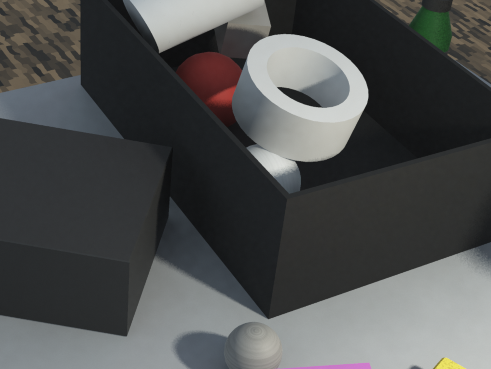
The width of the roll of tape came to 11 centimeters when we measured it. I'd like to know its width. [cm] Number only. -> 11
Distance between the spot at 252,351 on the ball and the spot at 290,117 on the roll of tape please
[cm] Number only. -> 21.7
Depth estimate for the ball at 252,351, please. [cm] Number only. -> 71
